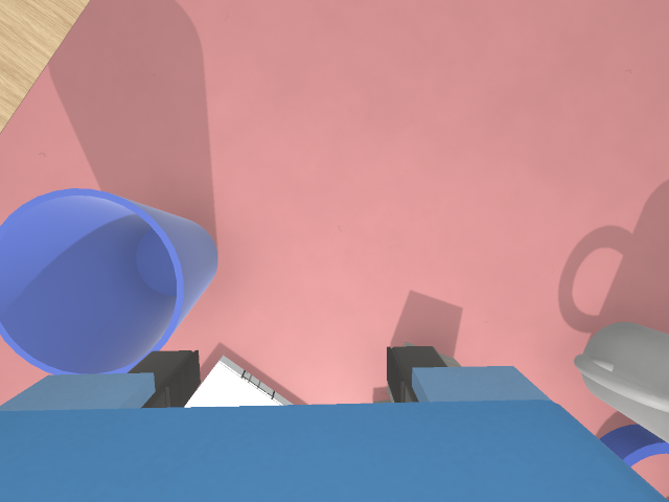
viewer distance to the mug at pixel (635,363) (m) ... 0.246
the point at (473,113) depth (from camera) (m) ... 0.268
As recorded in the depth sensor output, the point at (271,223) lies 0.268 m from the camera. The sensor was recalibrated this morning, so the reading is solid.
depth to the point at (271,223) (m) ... 0.268
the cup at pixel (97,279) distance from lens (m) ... 0.222
